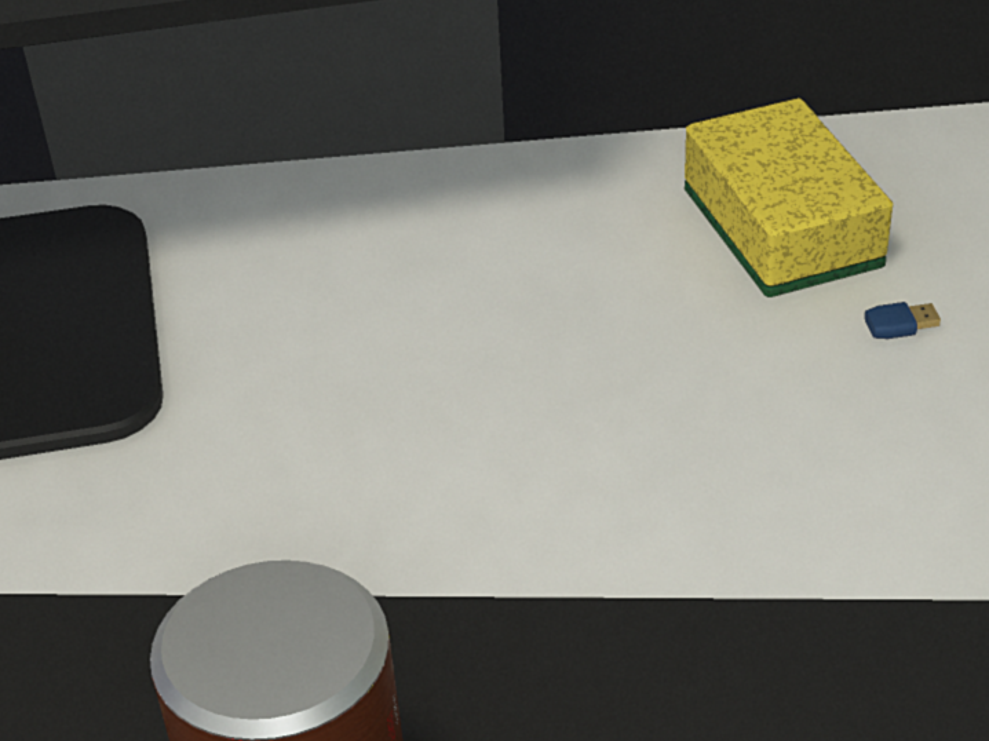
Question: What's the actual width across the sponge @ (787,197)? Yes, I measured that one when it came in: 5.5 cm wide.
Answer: From what you told me, 5.5 cm.

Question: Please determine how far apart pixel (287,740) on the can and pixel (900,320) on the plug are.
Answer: Straight line: 31.1 cm.

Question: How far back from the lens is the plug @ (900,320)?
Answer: It's 65.5 cm away.

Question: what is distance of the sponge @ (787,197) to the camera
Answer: Depth: 66.8 cm.

